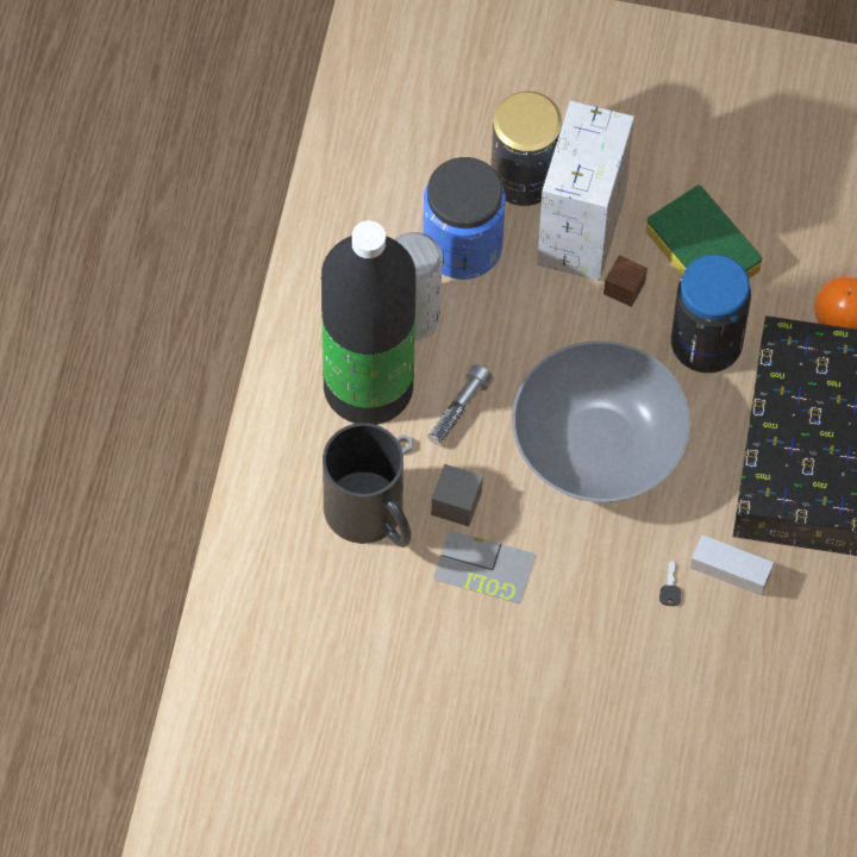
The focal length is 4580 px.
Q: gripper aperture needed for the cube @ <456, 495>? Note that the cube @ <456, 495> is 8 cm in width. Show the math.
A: Actual span ≈ 8.0 cm (from the question)
There's nothing to calculate: the width is 8.0 cm.
